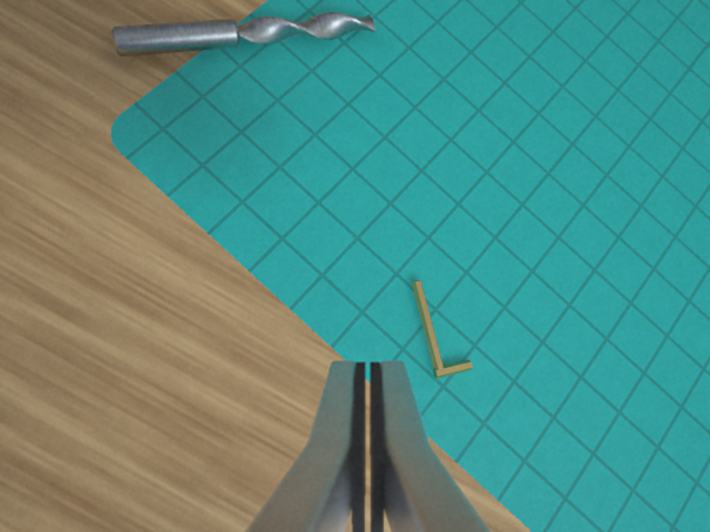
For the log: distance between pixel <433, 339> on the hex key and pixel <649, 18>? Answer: I get 220 mm.
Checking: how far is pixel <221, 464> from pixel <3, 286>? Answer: Close to 102 mm.
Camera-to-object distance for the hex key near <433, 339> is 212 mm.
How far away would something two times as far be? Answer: That comes to 424 mm.
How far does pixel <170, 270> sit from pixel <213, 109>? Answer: It comes to 72 mm.
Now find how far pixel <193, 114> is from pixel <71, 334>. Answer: I get 99 mm.
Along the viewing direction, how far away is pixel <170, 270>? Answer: The depth is 202 mm.
